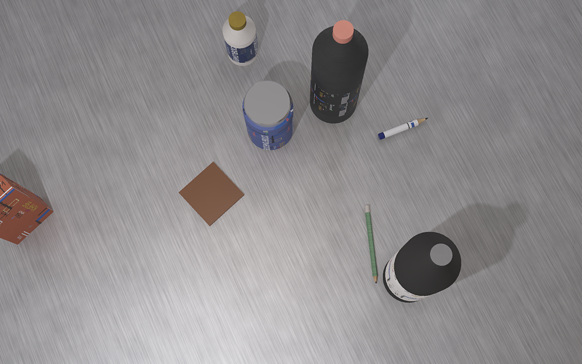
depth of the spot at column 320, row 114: 133.2 cm
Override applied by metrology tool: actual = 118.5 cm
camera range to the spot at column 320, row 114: 118.5 cm
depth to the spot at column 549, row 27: 124.5 cm
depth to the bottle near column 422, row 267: 91.4 cm
